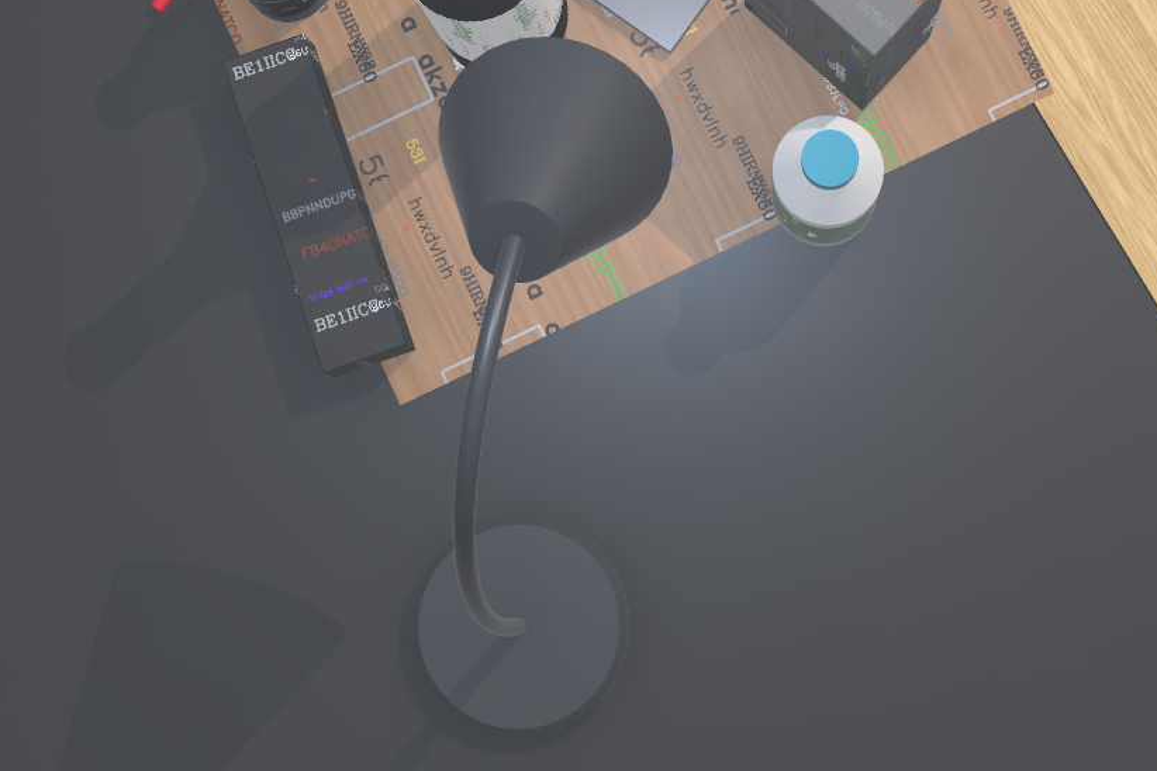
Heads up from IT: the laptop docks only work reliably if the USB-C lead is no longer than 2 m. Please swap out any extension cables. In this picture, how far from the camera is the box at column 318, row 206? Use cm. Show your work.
Actual size: about 5.2 cm
Endpoints: (274, 220), (362, 191)
Size in pixels = sqrt((362 - 274)^2 + (220 - 191)^2) = 93 px
Focal length: about 2330 px
Depth = focal length * actual size / size in pixels = 2330 * 5.2 / 93 = 130.3 cm
